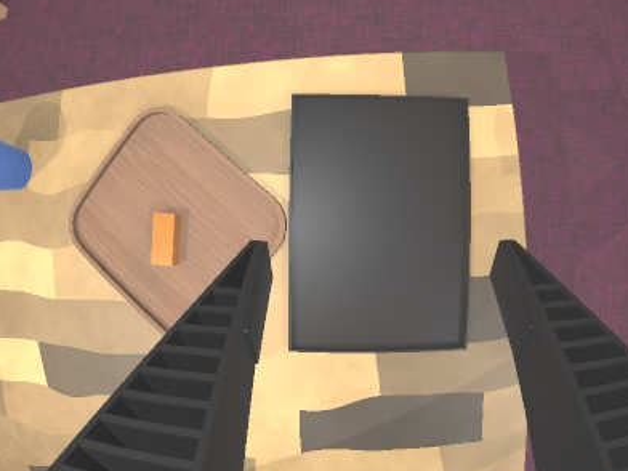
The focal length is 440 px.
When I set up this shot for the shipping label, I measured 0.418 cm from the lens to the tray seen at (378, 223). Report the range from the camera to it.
I think there's been a mix-up: it looks like 0.418 metres, not 0.418 cm.
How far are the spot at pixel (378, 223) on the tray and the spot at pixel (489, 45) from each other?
It's about 0.894 metres.
